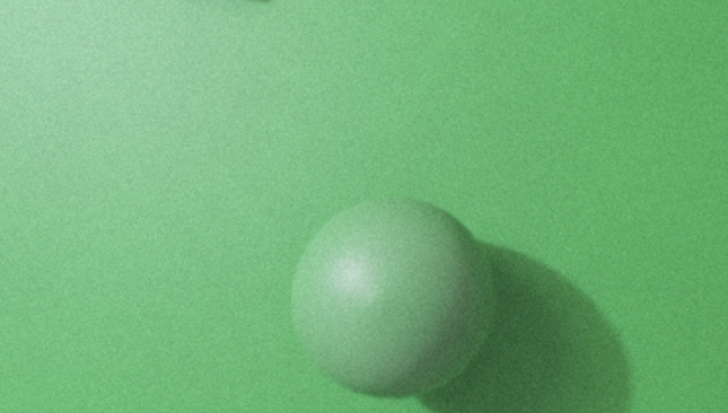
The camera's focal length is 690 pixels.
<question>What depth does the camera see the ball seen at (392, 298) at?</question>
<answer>Roughly 0.2 meters from the viewpoint.</answer>
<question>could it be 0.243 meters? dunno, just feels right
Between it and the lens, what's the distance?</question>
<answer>Roughly 0.2 meters.</answer>
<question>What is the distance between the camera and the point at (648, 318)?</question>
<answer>0.247 meters.</answer>
